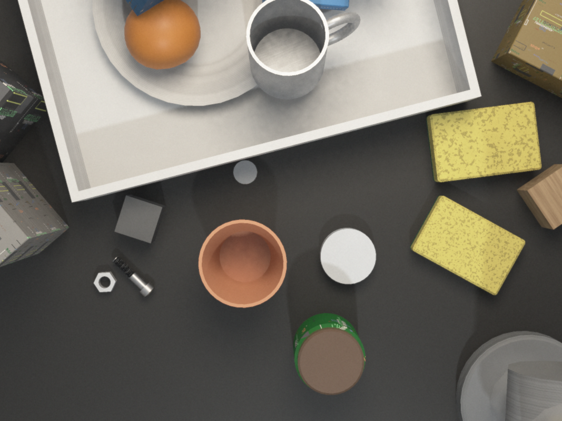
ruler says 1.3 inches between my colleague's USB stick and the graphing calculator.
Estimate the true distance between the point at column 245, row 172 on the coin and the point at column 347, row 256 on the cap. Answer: Close to 5.3 inches.
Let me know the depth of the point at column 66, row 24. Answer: The depth is 42.7 inches.
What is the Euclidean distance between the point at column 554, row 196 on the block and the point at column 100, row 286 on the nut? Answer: Looks like 18.1 inches.
